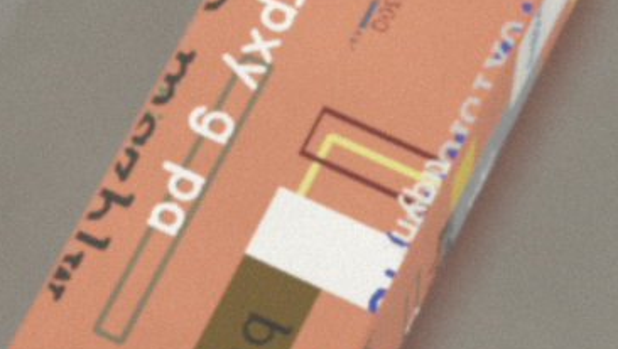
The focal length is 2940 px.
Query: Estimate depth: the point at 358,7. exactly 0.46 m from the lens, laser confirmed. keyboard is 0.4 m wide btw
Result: 0.46 m
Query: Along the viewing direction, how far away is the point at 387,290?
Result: 0.44 m
